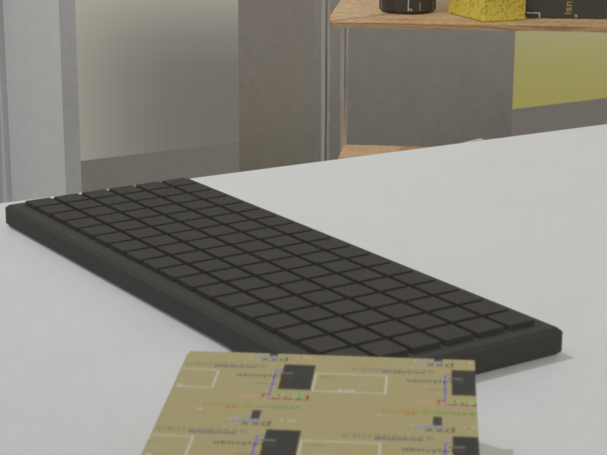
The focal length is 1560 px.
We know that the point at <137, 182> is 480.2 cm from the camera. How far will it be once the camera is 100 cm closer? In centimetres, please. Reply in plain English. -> Going by the figure you gave, it's 380.2 cm.
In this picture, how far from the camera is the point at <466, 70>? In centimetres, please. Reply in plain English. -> The depth is 349.3 cm.
